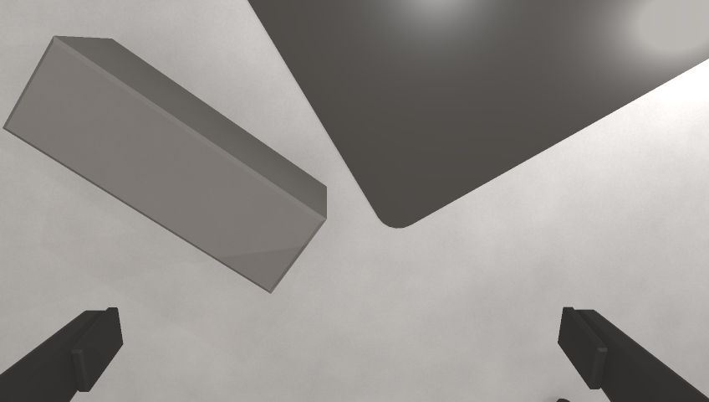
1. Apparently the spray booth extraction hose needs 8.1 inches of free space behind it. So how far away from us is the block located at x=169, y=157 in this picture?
6.6 inches.
